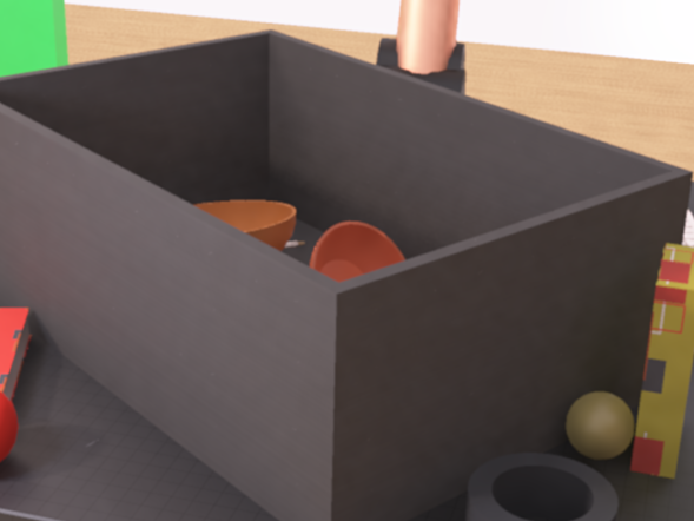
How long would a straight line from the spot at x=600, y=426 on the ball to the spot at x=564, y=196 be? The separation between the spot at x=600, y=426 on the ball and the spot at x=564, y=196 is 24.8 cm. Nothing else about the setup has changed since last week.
24.8 cm
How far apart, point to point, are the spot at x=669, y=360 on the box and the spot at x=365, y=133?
about 50.4 cm
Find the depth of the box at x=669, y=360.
about 102.6 cm
